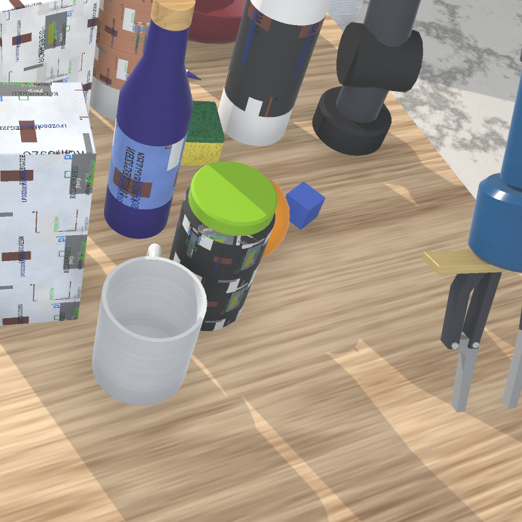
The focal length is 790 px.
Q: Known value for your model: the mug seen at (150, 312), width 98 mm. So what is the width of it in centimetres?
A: 9.8
